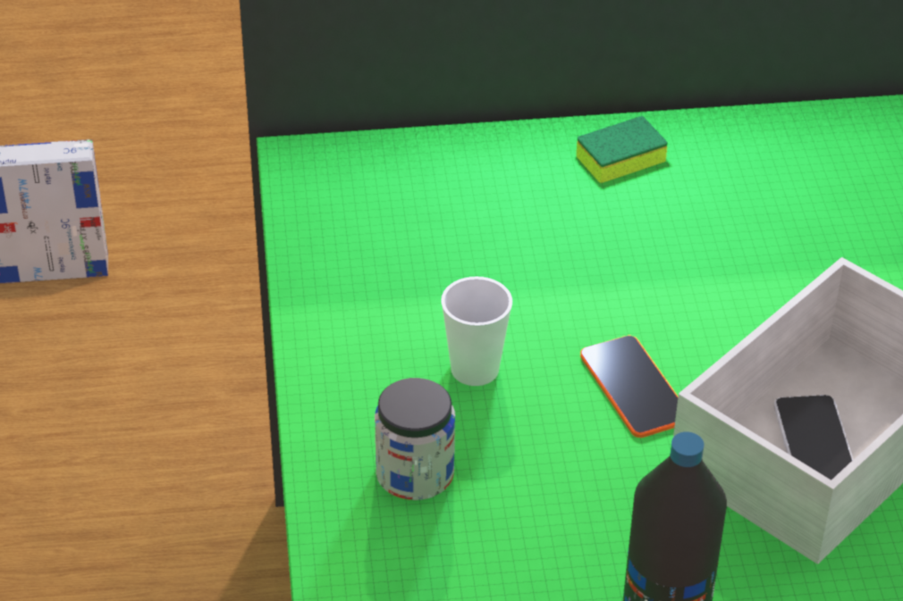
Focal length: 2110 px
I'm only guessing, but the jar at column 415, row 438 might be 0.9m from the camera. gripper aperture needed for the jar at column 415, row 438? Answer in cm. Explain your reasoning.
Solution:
Distance ≈ 226.6 cm
Edges: (375, 438), (454, 438)
Apparent size = 454 - 375 = 79 px
Physical size = distance × apparent size / focal length = 226.6 × 79 / 2110 = 8.5 cm
